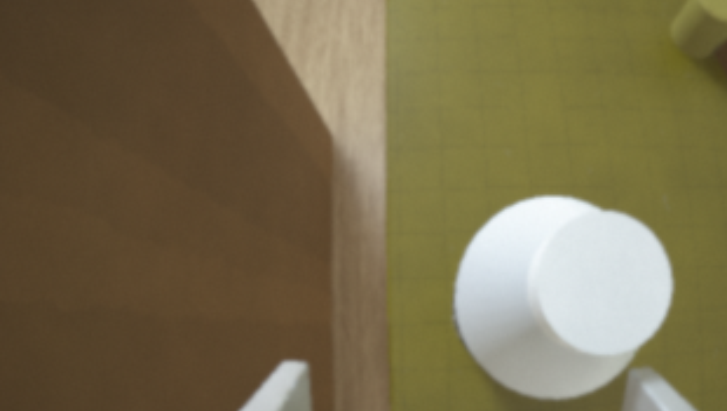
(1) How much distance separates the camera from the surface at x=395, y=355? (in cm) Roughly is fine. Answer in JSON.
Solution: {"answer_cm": 25}
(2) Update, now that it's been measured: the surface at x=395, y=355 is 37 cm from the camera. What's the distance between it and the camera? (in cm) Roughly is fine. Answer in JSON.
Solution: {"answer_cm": 37}
